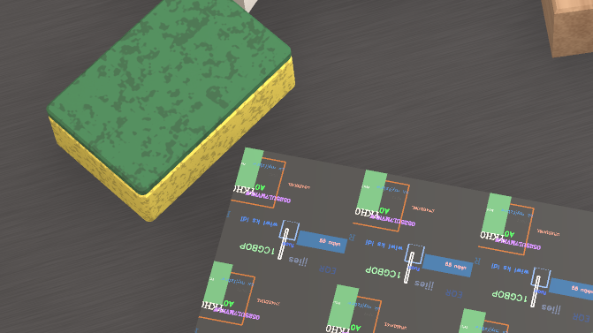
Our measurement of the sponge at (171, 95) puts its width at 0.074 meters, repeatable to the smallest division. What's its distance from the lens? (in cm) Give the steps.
Physical size = 7.4 cm (from the question)
Opposite edges: (120, 39), (226, 150)
Apparent size = sqrt((226 - 120)**2 + (150 - 39)**2) = 153 px
Focal length ~ 2750 px
Depth = focal length * physical size / apparent size = 2750 * 7.4 / 153 = 133.0 cm
